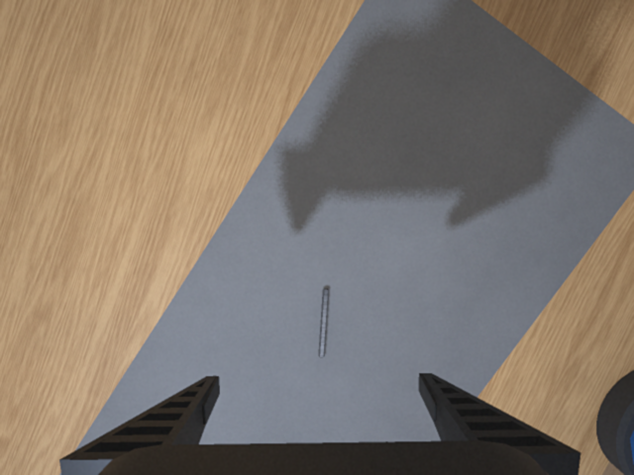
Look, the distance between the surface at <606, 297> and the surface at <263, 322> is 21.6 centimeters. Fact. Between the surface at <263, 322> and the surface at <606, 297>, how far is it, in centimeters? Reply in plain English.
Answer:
A string stretched from the surface at <606, 297> to the surface at <263, 322> would measure 21.6 centimeters.
